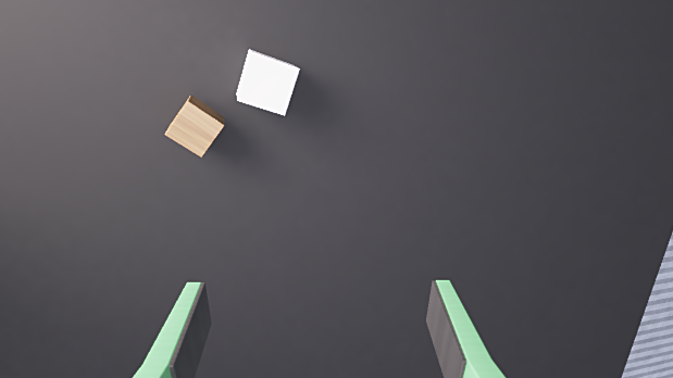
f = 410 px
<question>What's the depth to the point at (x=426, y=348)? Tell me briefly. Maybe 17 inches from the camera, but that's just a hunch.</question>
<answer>Maybe 20.7 inches.</answer>
